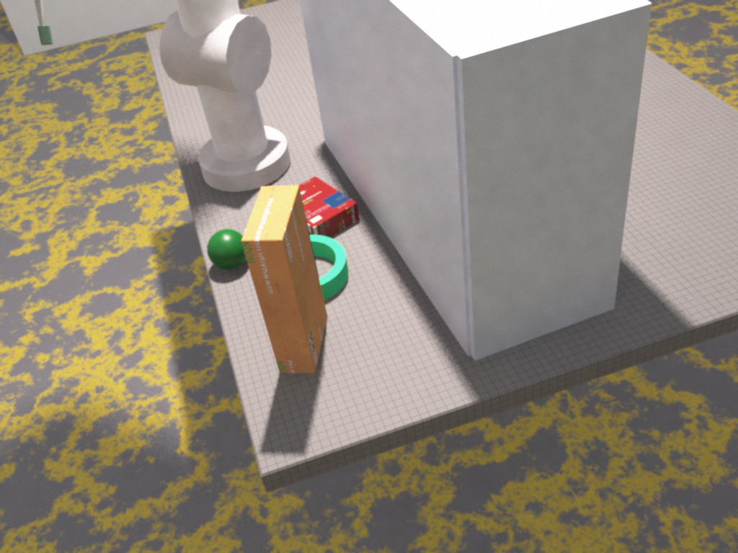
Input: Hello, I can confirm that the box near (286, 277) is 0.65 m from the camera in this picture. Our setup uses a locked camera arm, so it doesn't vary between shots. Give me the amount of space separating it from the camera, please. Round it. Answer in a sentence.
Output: It's 0.65 m.
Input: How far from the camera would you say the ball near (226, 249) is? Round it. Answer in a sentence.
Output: The camera is 0.83 m from the ball near (226, 249).
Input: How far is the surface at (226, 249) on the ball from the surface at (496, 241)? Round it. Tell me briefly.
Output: 0.32 m
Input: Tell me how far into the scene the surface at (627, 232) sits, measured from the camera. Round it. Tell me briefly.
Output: 0.82 m from the camera.
